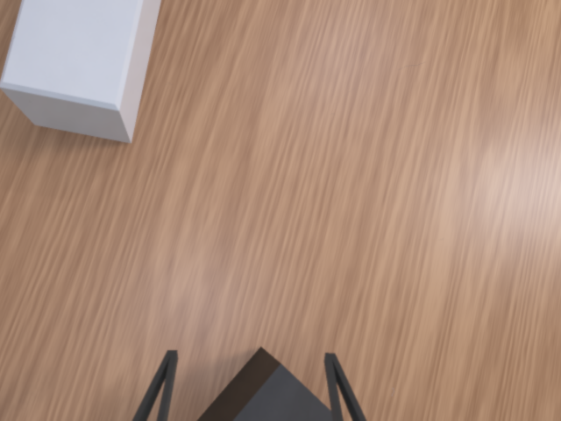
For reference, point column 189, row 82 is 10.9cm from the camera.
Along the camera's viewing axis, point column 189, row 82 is 10.9cm out.
